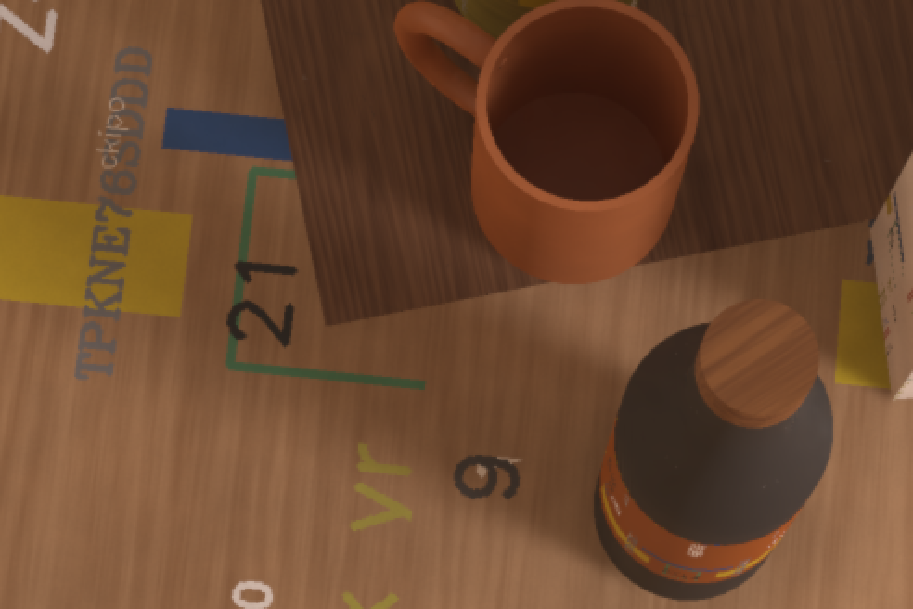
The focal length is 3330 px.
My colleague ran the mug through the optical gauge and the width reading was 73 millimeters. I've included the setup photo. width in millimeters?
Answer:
73
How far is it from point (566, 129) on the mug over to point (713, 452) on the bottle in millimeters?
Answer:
224
